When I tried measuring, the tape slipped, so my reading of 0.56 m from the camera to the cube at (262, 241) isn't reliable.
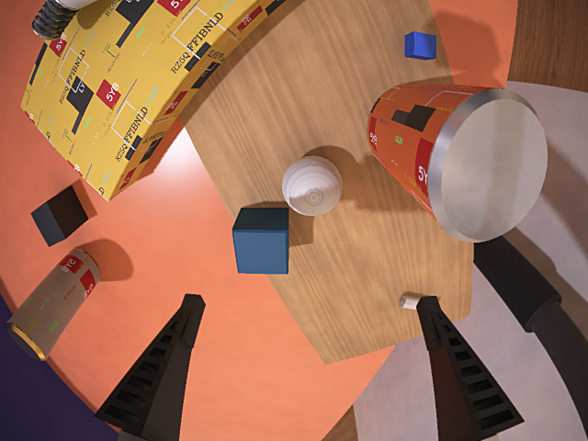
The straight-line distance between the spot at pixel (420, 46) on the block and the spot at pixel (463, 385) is 0.19 m.
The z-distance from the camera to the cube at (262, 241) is 0.19 m.
